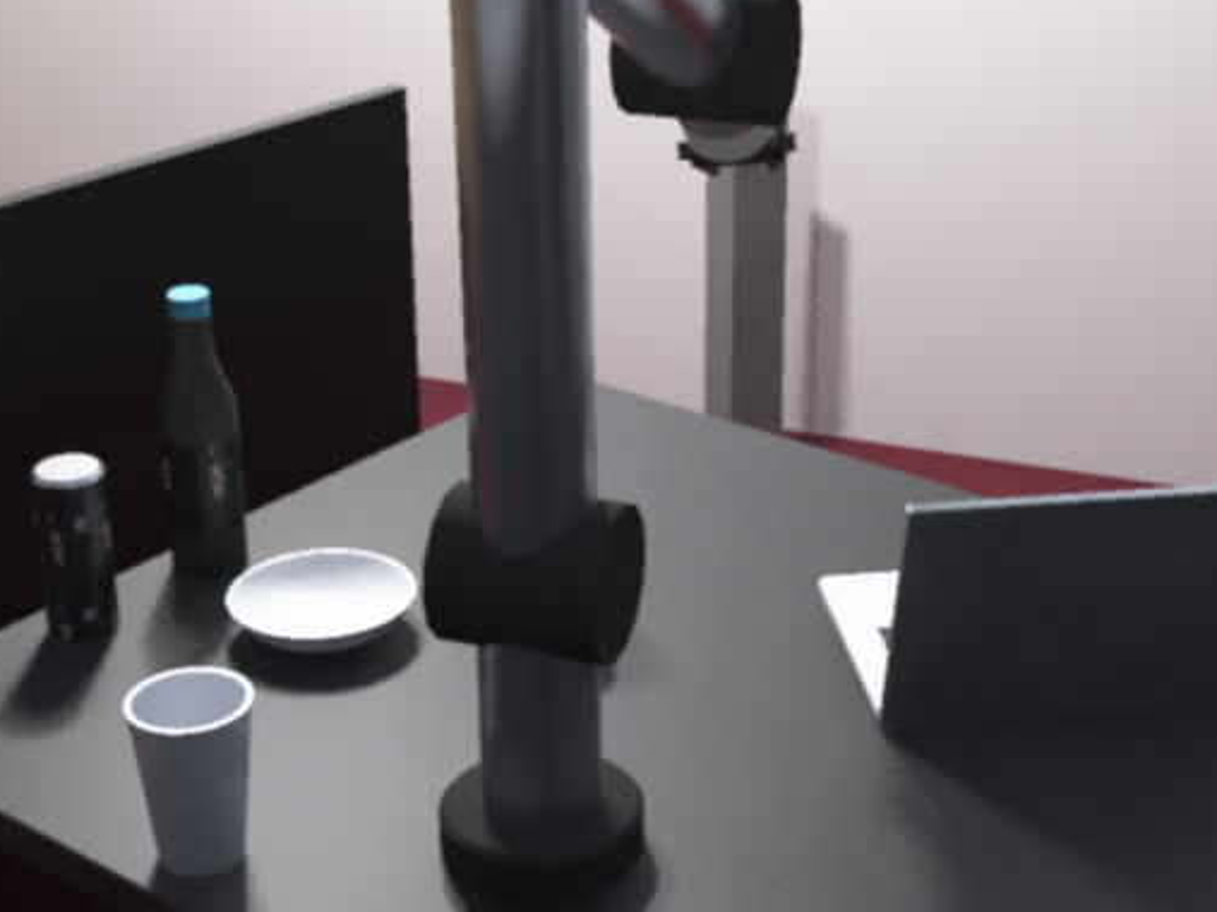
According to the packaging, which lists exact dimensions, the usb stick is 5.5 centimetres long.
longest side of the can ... 14 centimetres
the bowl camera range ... 170 centimetres
